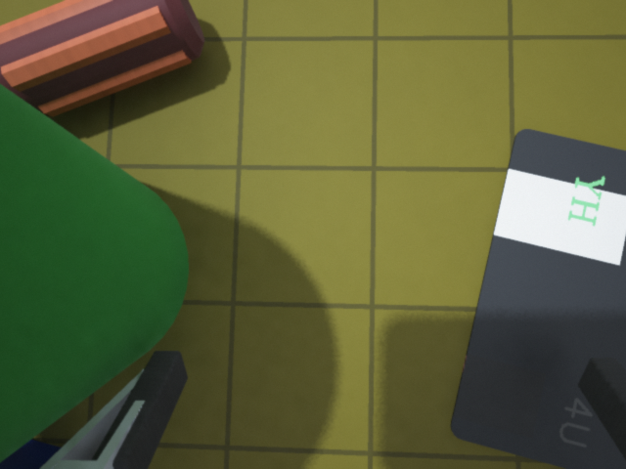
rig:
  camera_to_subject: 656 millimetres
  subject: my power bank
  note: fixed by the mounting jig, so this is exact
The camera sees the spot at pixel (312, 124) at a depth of 108 millimetres.
